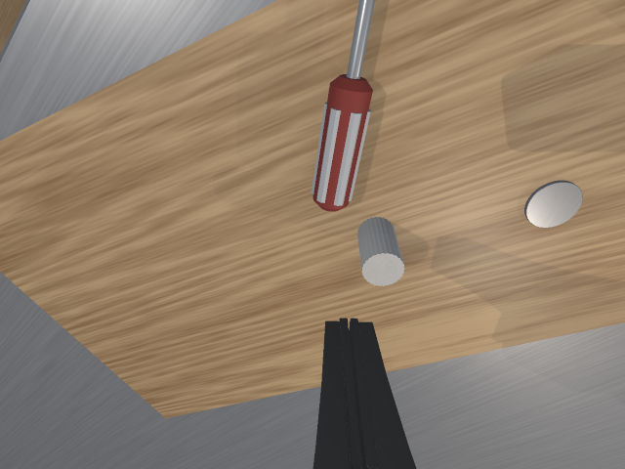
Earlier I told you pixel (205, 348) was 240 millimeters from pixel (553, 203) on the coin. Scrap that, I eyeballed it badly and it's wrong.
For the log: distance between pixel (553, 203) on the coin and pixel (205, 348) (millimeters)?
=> roughly 203 millimeters
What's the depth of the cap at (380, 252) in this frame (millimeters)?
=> roughly 142 millimeters
